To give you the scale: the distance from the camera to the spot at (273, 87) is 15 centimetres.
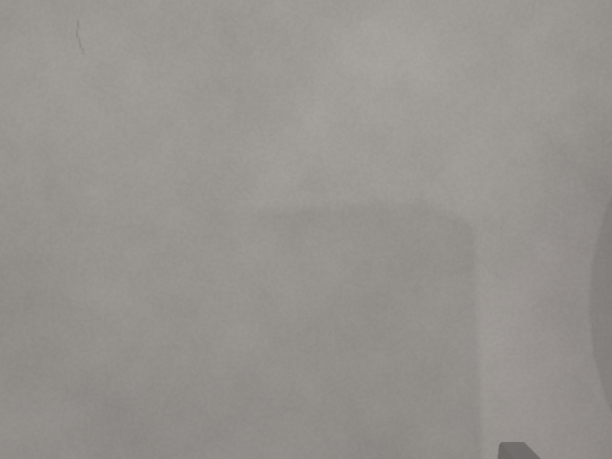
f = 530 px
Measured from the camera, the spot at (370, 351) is 16 centimetres away.
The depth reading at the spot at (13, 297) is 15 centimetres.
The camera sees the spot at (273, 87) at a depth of 15 centimetres.
